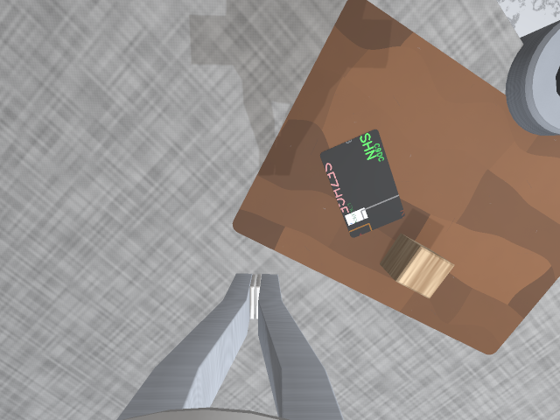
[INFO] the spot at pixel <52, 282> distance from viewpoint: 24.5 centimeters.
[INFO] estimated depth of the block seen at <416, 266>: 21.4 centimeters.
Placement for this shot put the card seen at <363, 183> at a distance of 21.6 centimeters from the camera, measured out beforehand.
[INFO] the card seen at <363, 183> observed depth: 21.6 centimeters.
